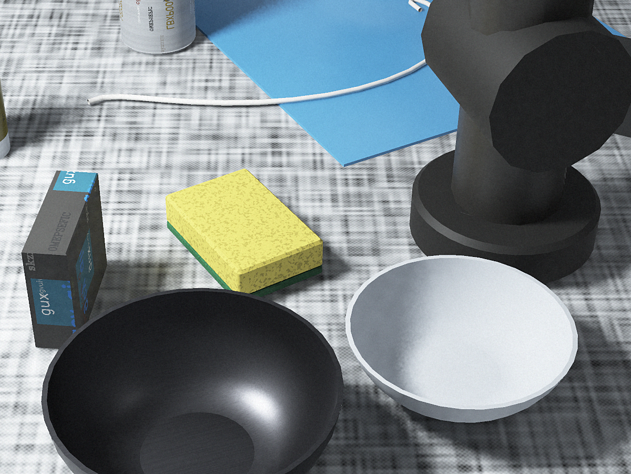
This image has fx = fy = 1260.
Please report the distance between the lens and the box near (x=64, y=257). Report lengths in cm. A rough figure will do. 76 cm
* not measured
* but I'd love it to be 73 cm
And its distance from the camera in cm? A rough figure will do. 76 cm
